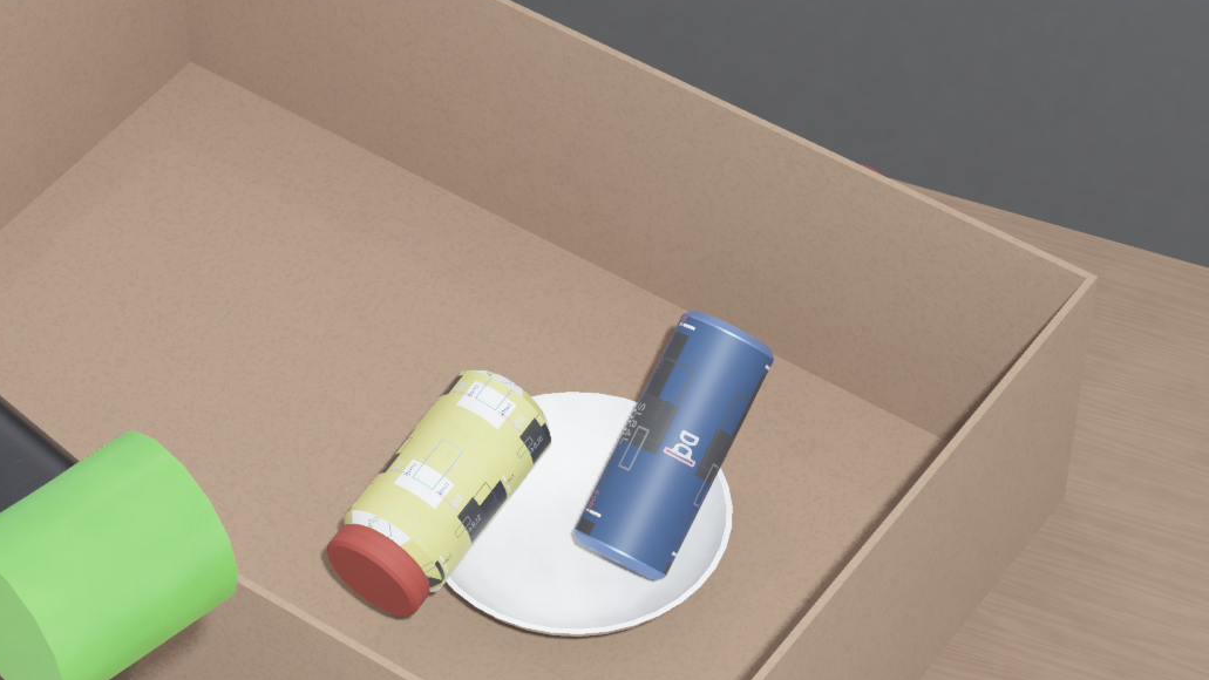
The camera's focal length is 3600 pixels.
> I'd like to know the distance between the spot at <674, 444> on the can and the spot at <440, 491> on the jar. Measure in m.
I get 0.13m.
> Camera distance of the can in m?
About 1.84m.
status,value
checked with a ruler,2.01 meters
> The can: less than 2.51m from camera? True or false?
true
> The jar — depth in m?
1.97m.
